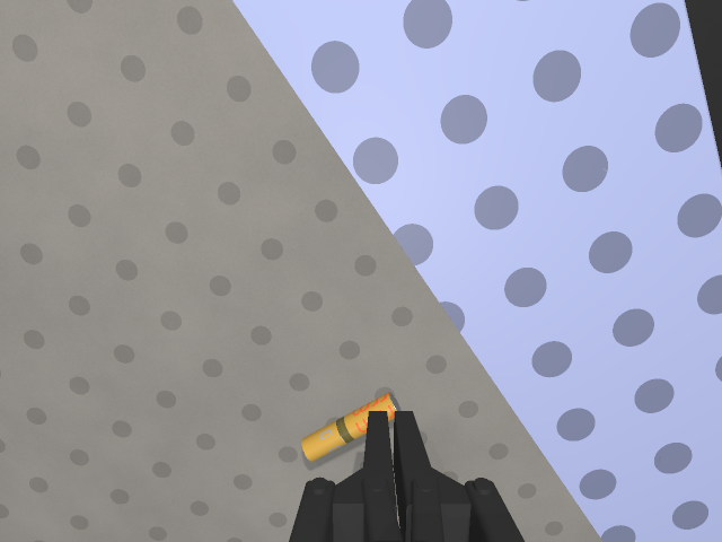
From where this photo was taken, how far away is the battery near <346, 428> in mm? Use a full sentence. In camera coordinates, the battery near <346, 428> has a depth of 176 mm.
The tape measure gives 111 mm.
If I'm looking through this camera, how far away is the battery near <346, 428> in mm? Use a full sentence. The battery near <346, 428> sits 111 mm from the camera.
